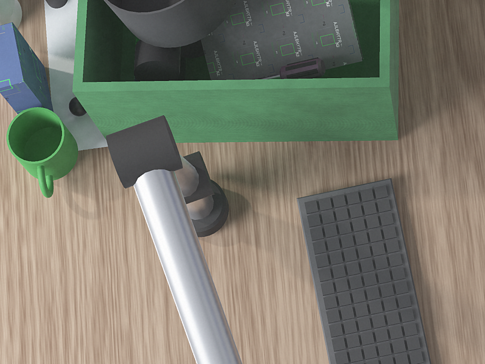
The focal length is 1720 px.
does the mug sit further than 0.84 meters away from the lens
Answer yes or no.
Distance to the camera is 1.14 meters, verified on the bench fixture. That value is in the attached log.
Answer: yes
